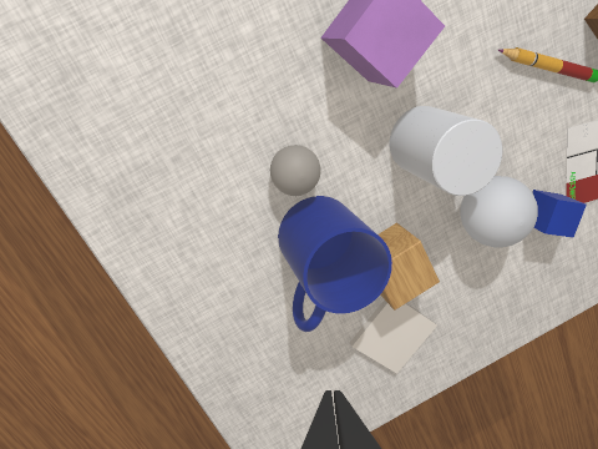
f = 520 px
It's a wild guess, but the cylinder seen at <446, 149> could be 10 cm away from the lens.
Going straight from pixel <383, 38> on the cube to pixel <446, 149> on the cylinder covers 9.6 cm.
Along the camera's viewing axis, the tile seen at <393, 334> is 54.6 cm out.
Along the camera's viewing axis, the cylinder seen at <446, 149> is 40.6 cm out.
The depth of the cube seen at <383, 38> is 38.7 cm.
